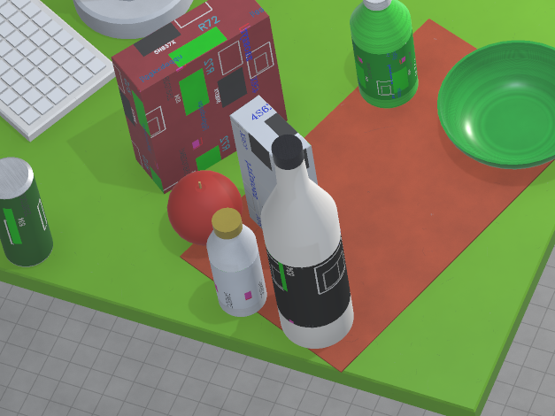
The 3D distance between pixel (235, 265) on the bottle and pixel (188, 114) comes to 0.2 m.
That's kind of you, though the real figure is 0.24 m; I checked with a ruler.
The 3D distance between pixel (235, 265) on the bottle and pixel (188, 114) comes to 0.24 m.
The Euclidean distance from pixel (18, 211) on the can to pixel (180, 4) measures 0.45 m.
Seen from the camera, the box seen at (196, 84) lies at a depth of 4.06 m.
